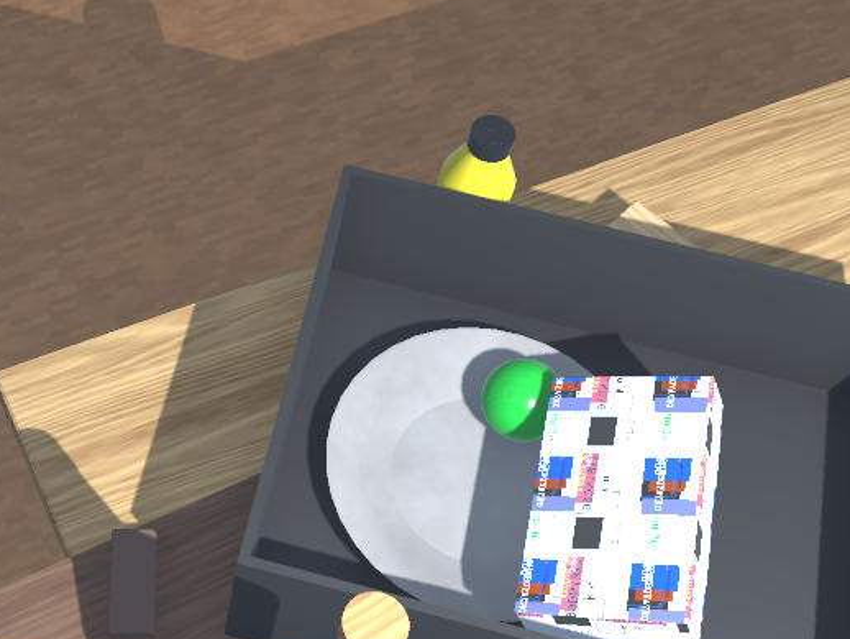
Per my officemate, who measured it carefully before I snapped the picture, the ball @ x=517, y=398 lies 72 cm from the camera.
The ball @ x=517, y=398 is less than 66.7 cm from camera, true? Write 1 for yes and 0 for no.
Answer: 0
